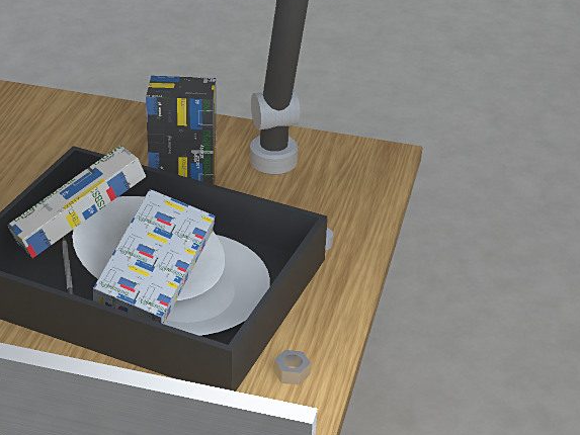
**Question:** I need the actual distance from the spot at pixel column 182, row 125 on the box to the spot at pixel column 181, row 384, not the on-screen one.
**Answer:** 65.8 centimetres

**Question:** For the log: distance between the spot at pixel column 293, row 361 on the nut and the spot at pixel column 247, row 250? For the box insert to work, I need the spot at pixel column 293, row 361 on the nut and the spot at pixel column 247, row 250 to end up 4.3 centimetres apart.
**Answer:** My estimate is 21.2 centimetres.

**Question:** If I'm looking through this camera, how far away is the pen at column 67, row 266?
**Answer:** Estimated at 158.5 centimetres.

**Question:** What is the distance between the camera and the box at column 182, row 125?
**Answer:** Depth: 168.3 centimetres.

